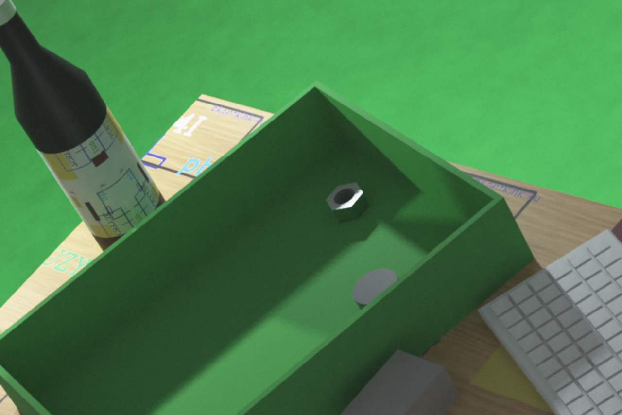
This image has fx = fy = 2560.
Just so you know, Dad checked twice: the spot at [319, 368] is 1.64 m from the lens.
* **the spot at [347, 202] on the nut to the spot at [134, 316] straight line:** 0.18 m
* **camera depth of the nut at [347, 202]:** 1.8 m
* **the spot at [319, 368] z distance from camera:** 1.64 m
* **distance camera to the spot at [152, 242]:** 1.82 m
